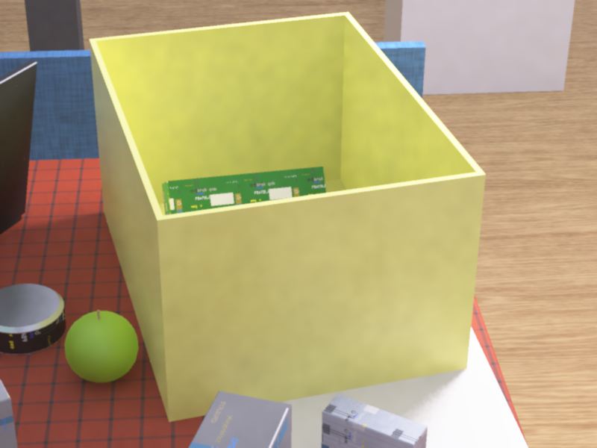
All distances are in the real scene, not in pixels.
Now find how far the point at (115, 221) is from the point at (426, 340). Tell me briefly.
Around 38.9 cm, point to point.

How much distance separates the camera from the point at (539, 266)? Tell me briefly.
Close to 285.1 cm.

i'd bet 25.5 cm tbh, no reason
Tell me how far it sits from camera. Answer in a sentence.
It's about 285.1 cm away.

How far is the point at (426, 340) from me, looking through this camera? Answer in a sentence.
That's 123.5 cm.

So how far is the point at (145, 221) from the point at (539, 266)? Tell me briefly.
roughly 182.3 cm

